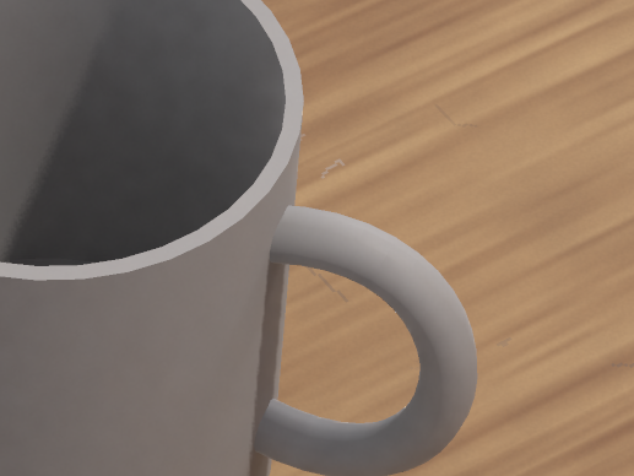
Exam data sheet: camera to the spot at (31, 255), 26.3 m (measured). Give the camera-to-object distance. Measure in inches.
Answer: I think there's been a mix-up: it looks like 26.3 inches, not 26.3 m.
